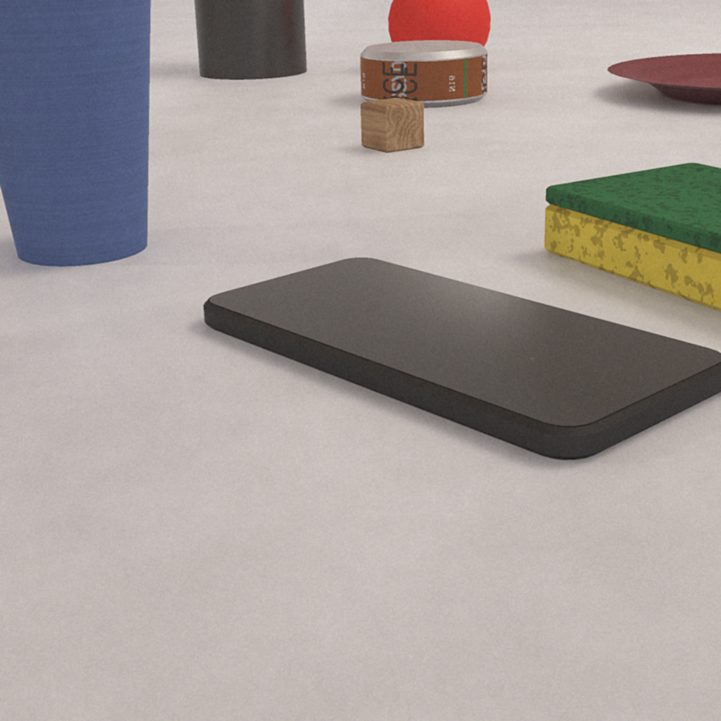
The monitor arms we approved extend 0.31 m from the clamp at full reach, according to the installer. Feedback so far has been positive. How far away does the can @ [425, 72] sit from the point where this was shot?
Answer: roughly 0.75 m
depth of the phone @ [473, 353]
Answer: roughly 0.31 m
